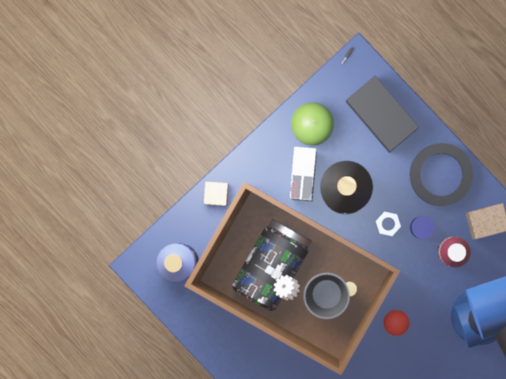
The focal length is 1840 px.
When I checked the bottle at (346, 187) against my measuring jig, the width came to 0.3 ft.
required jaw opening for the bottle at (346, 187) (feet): 0.3
